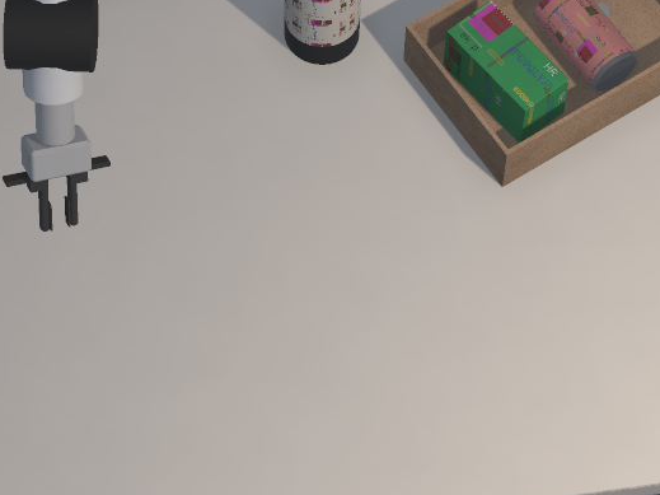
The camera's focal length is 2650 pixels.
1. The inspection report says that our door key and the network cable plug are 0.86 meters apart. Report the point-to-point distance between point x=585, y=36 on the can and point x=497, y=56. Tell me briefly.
The Euclidean distance from point x=585, y=36 on the can to point x=497, y=56 measures 0.11 meters.
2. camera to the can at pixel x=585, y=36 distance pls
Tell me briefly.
The camera sees the can at pixel x=585, y=36 at a depth of 3.02 meters.
